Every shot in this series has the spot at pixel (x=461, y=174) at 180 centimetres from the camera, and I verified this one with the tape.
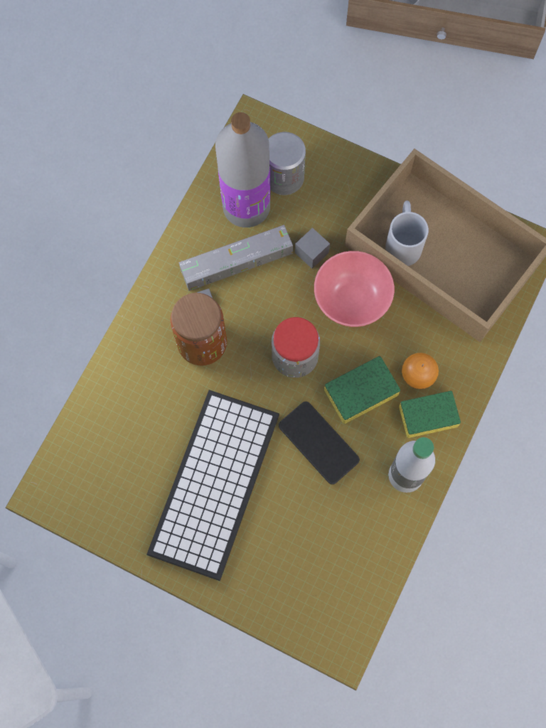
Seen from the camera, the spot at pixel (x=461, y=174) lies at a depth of 180 centimetres.
